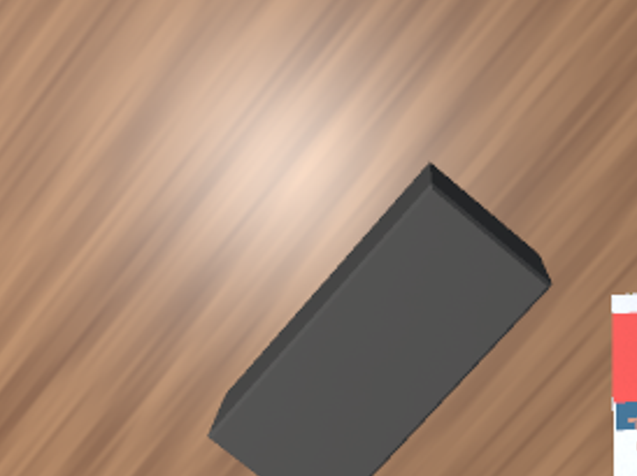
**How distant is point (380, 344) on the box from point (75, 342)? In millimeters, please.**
73

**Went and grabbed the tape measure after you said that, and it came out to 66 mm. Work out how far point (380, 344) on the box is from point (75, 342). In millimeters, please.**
66

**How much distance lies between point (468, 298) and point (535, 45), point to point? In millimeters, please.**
49

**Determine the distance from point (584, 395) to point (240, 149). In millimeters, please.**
84

